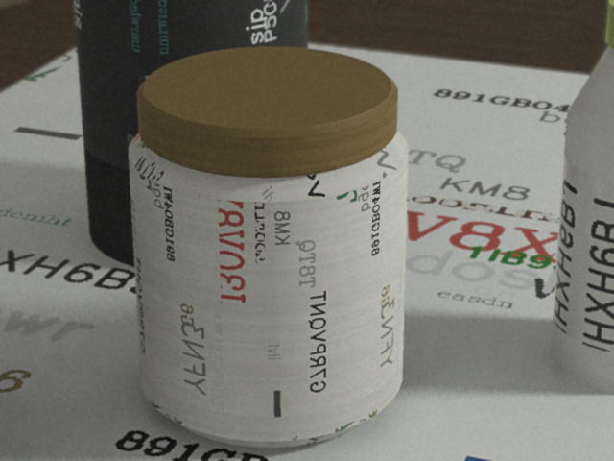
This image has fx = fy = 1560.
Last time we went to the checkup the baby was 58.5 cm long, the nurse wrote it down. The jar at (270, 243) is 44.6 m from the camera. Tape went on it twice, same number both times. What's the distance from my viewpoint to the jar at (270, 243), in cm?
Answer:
It looks closer to 44.6 cm, so I'd double-check that 44.6 m.
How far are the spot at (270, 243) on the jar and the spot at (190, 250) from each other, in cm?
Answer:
~2.5 cm
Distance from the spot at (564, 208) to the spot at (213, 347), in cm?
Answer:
~12.5 cm
